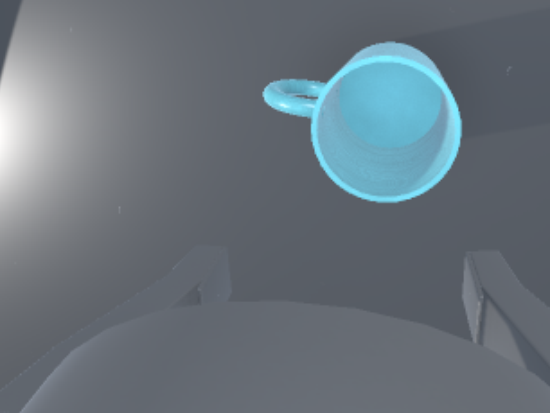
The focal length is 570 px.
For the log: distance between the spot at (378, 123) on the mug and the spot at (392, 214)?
Roughly 7 cm
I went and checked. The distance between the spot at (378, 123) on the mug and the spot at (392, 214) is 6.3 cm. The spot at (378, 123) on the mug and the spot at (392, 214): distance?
6.3 cm
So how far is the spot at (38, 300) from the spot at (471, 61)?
Roughly 39.2 cm
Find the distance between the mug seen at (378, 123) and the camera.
Roughly 34.8 cm
